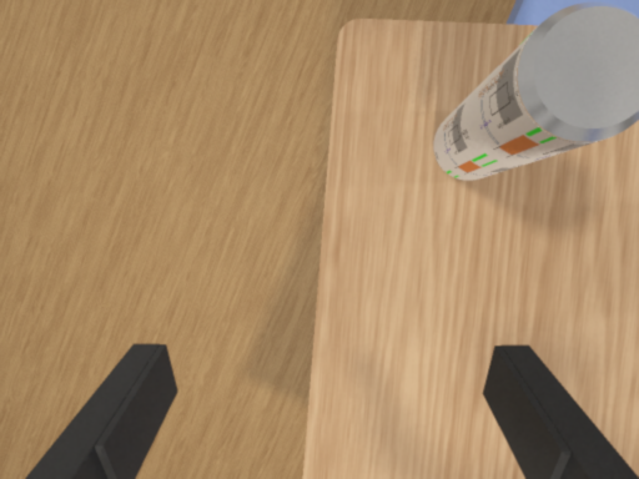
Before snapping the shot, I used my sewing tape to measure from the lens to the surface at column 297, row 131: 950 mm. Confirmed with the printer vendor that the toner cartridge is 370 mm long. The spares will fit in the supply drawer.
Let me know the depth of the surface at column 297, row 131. 950 mm
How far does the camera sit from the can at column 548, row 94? 130 mm
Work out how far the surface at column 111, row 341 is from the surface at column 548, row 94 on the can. 1191 mm
